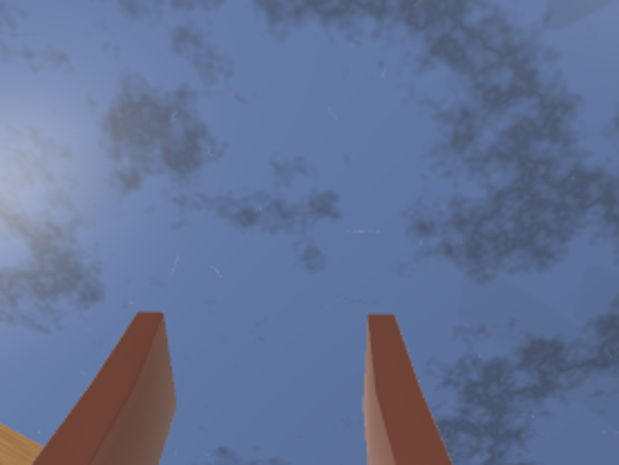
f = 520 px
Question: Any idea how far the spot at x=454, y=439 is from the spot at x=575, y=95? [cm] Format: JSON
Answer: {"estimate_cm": 16}

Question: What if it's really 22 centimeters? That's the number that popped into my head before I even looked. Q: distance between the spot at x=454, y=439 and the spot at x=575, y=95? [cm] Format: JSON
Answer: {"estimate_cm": 16}

